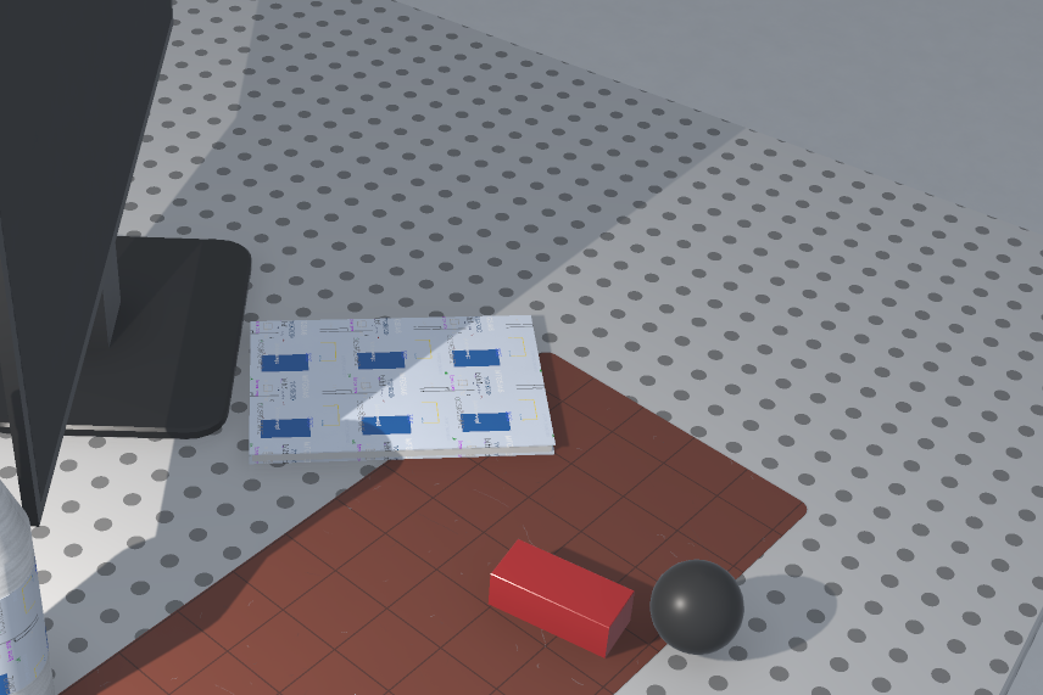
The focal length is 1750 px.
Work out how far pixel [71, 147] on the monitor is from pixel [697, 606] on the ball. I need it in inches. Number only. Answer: 18.1
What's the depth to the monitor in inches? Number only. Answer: 40.7
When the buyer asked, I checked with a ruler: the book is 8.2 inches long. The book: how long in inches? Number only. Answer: 8.2
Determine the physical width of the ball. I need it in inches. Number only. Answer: 2.2
